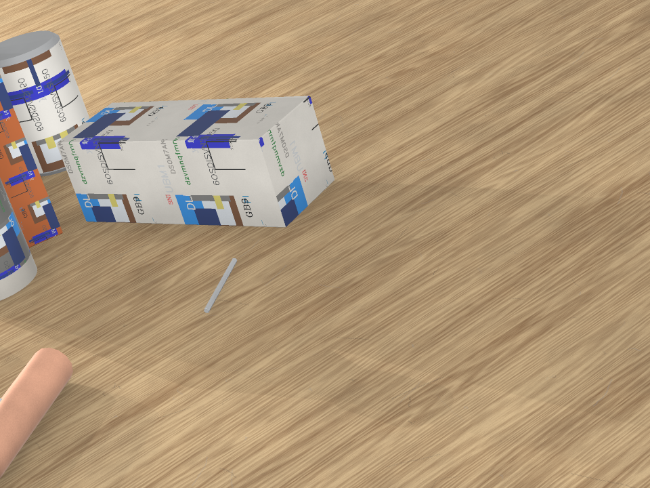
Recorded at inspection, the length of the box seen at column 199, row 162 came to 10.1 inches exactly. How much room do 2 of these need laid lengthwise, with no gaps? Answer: 20.2 inches
